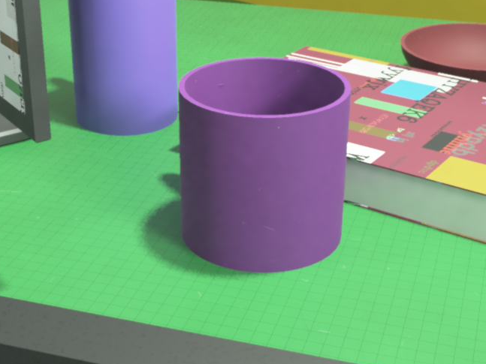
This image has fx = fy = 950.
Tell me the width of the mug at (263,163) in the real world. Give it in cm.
~8.5 cm
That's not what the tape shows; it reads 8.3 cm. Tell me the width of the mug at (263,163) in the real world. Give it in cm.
8.3 cm
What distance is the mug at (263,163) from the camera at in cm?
~44.4 cm
